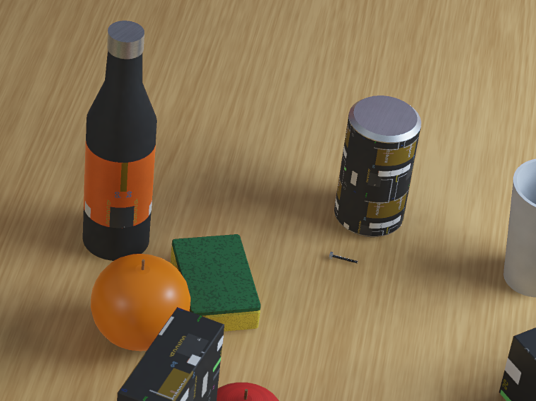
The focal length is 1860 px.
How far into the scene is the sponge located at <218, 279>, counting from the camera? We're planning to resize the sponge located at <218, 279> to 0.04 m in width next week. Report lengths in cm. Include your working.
Actual size ~ 5.9 cm
Endpoints: (189, 291), (250, 273)
Size in pixels = sqrt((250 - 189)**2 + (291 - 273)**2) = 64 px
Depth = focal length * actual size / size in pixels = 1860 * 5.9 / 64 = 171.5 cm
